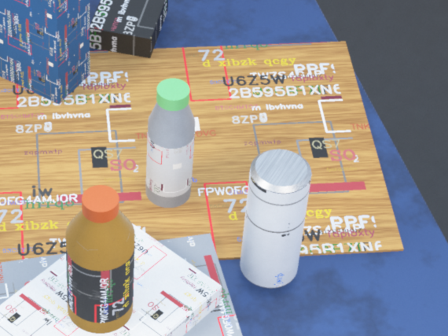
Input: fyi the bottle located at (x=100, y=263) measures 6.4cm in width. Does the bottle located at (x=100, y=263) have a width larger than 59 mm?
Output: Yes.
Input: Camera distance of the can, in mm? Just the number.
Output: 1448
